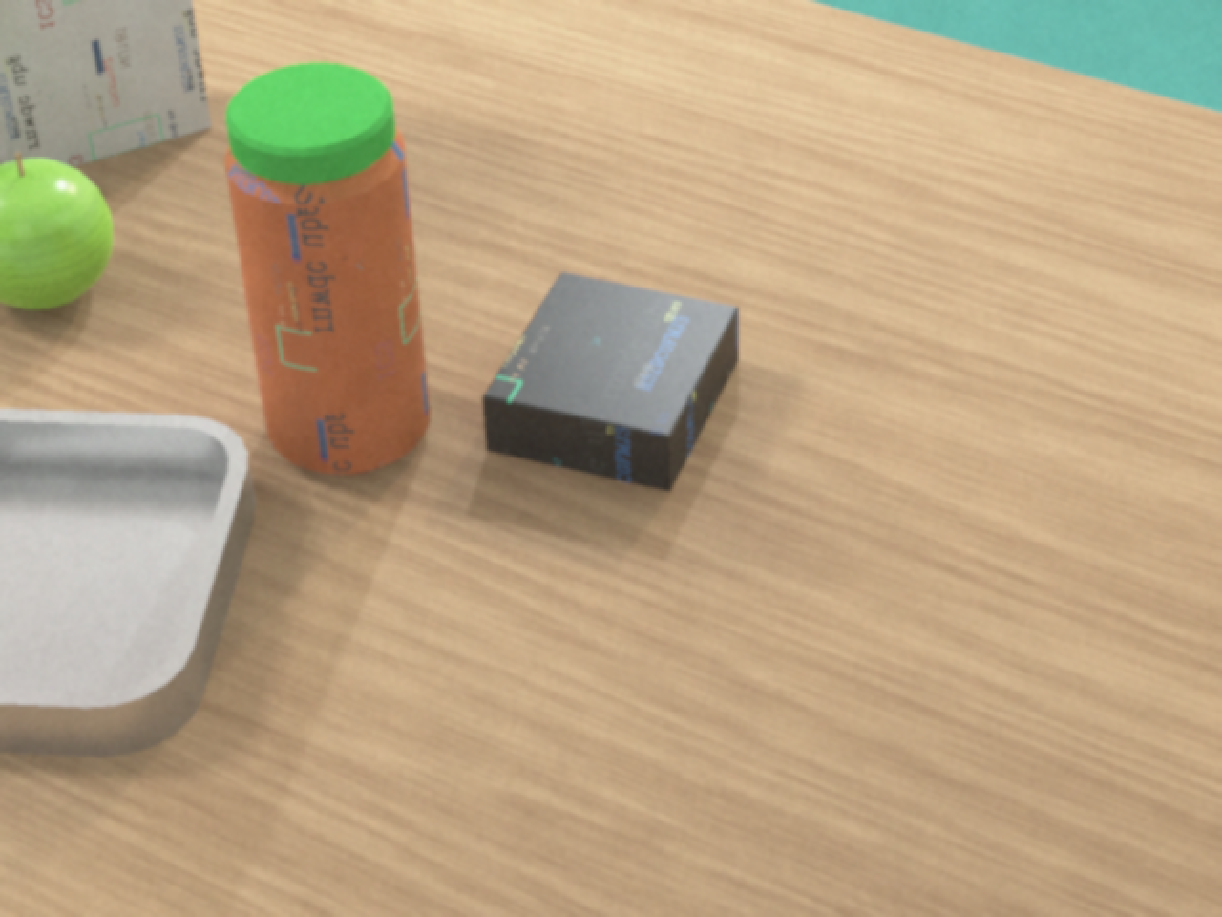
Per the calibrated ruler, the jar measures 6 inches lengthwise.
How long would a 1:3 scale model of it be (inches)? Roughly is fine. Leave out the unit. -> 2
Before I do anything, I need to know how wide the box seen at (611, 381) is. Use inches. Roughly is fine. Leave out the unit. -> 3
